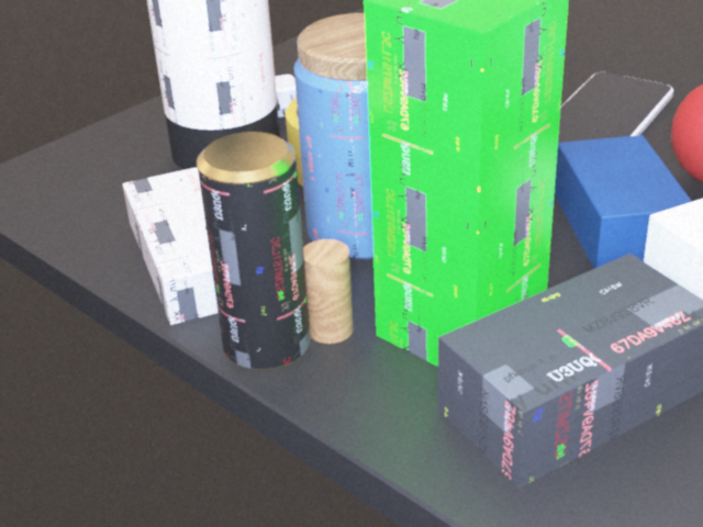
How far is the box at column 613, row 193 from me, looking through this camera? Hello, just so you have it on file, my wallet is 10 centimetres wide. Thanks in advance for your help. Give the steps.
Physical span: about 7.3 cm
Edges: (567, 219), (665, 167)
Apparent span = sqrt((665 - 567)^2 + (219 - 167)^2) = 111 px
Focal length: about 1070 px
Distance = focal length * physical span / apparent span = 1070 * 7.3 / 111 = 70.4 cm
